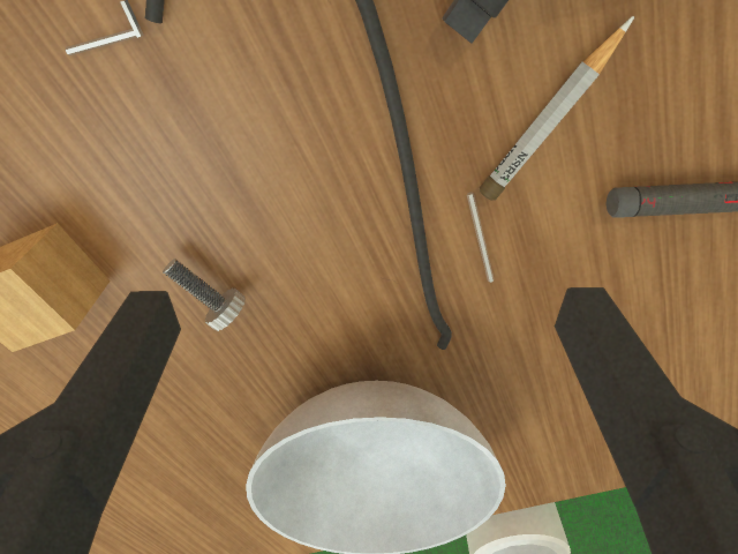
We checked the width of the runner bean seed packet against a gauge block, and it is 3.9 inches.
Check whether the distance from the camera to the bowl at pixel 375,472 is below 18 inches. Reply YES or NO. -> YES
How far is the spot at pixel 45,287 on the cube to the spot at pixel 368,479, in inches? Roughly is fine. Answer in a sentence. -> The segment joining the spot at pixel 45,287 on the cube and the spot at pixel 368,479 has a length of 10 inches.
